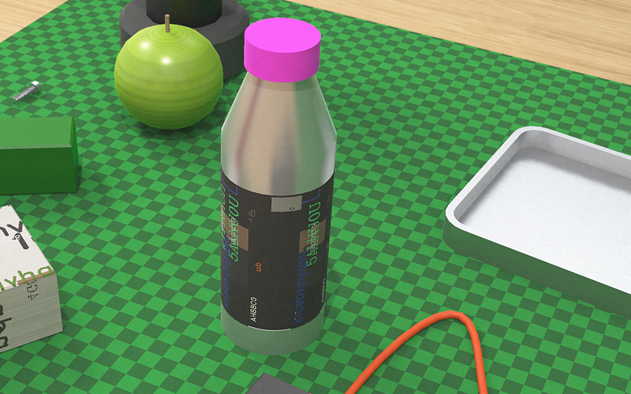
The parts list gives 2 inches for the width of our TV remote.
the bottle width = 1.9 inches
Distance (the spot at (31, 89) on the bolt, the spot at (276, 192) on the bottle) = 11.2 inches
